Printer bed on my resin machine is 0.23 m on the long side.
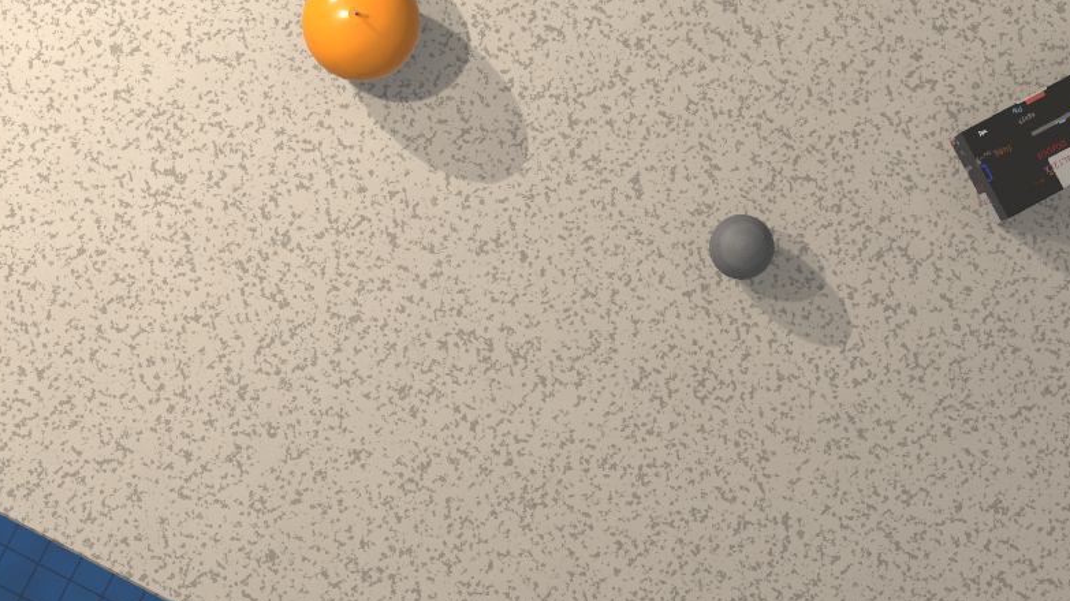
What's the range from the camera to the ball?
about 1.62 m

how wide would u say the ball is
about 0.04 m

